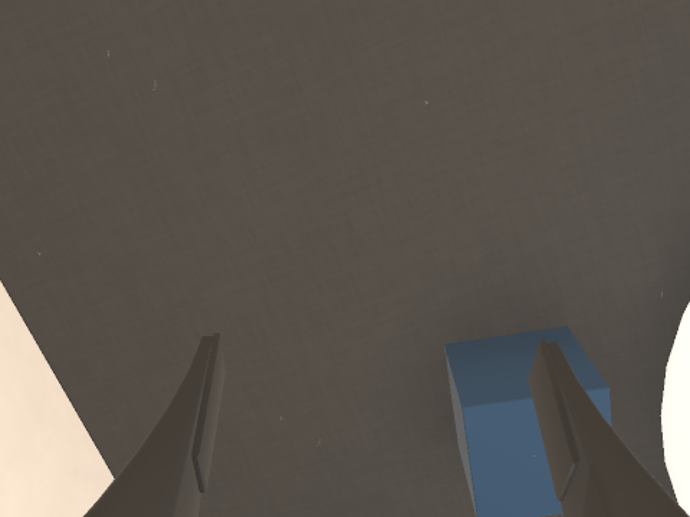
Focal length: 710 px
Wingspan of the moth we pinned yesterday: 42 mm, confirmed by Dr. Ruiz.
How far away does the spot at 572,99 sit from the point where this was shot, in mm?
270
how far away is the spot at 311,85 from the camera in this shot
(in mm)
269
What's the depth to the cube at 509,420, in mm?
257
